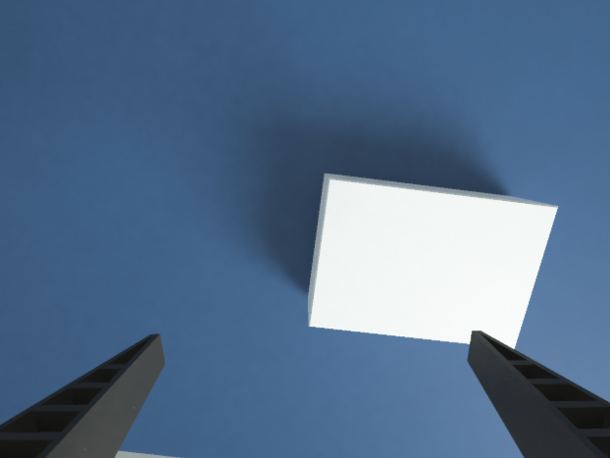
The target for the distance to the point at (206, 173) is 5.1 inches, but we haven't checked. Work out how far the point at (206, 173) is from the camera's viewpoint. 7.3 inches
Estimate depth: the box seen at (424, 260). 6.2 inches
